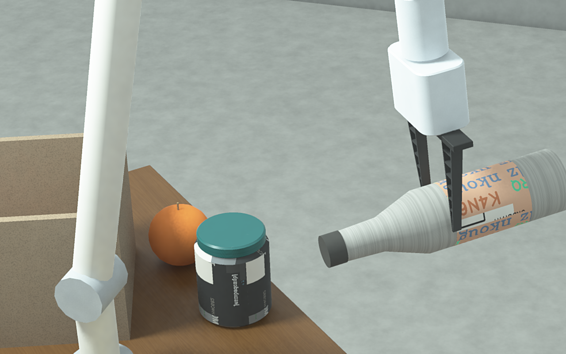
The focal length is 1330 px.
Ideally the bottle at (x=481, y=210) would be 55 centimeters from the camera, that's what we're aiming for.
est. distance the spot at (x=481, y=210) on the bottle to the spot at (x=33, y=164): 66 centimeters.
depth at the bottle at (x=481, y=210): 119 centimeters.
